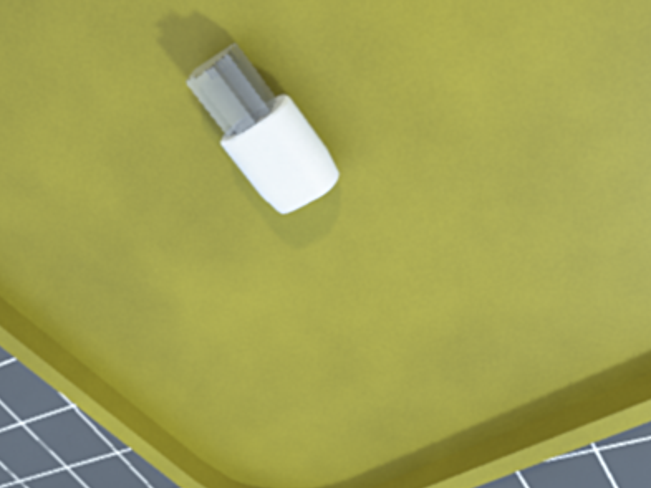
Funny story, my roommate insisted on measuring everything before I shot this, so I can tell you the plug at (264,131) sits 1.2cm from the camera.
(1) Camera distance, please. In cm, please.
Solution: Roughly 15.8cm. The 1.2cm figure must have the wrong number or unit.
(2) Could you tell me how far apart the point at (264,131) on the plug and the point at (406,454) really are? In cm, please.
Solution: 11.6cm.
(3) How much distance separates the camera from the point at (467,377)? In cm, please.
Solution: 20.6cm.
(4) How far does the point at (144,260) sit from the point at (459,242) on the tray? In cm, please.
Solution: 8.1cm.
